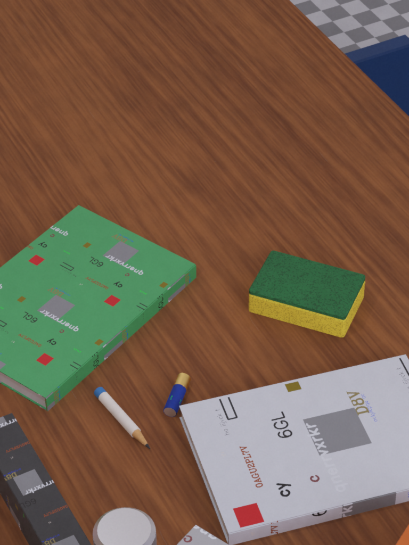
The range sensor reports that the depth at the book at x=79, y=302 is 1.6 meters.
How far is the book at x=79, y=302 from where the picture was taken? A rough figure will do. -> 1.6 meters.
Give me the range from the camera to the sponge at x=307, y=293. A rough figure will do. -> 1.6 meters.
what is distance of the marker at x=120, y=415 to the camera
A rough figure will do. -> 1.5 meters.
